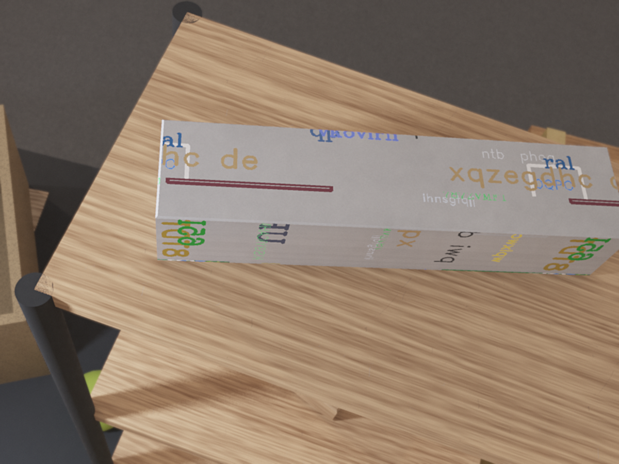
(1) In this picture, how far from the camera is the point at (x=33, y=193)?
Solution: 99.5 cm.
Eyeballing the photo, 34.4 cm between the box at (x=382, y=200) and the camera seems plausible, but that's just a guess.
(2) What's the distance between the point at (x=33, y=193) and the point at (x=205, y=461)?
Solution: 48.6 cm.
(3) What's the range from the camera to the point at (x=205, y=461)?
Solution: 67.4 cm.
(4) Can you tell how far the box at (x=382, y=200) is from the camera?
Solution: 32.1 cm.
